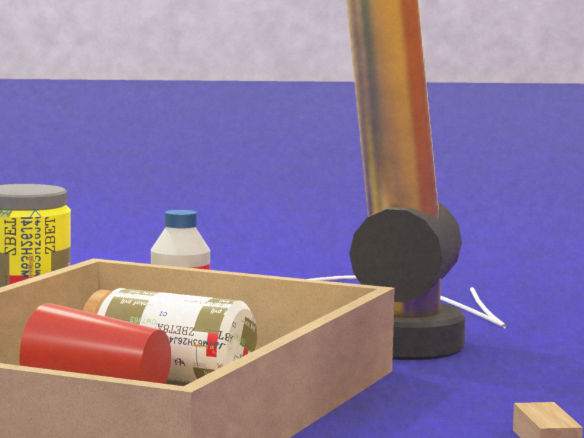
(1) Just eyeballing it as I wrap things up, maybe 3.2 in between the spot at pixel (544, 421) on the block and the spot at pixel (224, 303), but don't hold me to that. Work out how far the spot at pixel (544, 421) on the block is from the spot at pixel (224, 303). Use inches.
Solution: around 11.6 in
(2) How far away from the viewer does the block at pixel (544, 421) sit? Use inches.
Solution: around 49 in
